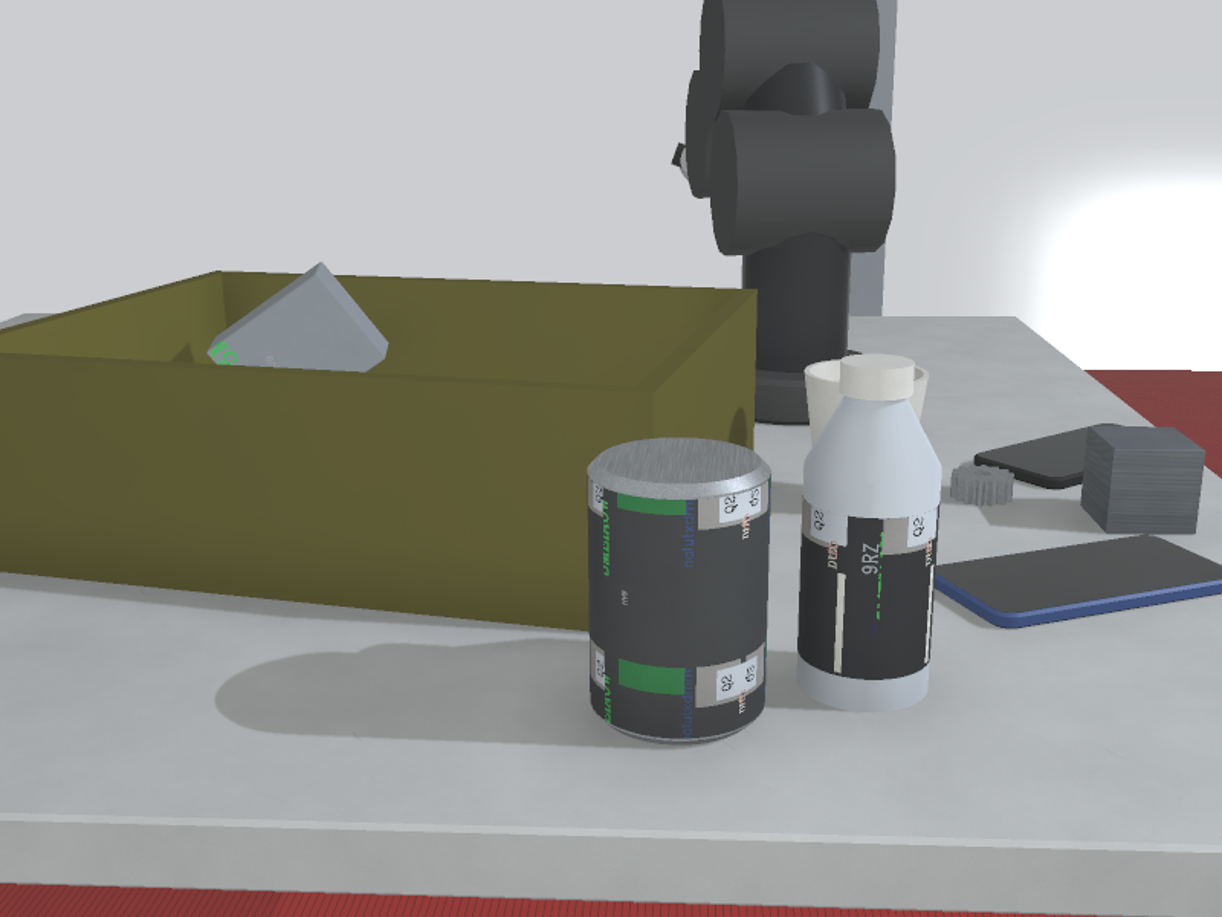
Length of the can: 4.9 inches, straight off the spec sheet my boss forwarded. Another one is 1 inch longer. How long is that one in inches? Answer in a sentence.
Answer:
It works out to 5.9 inches.
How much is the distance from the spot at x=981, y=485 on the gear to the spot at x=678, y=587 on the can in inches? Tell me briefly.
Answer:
14.4 inches
